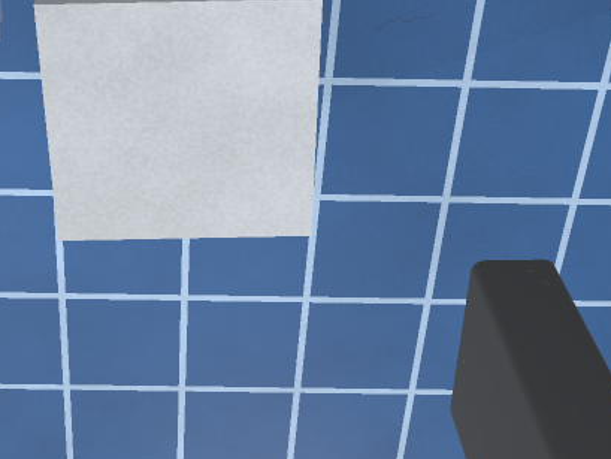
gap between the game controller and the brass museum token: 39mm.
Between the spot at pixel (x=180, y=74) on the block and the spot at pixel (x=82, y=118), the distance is 18mm.
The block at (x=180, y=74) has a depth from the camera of 176mm.
